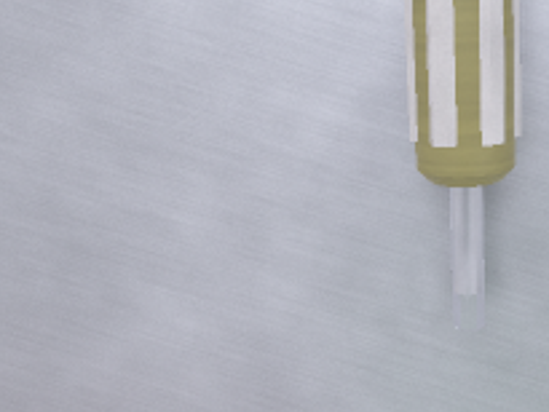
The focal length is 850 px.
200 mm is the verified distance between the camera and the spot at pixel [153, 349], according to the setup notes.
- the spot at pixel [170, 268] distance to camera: 194 mm
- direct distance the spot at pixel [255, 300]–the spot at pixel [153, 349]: 28 mm
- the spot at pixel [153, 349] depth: 200 mm
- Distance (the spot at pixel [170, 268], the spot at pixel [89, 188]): 24 mm
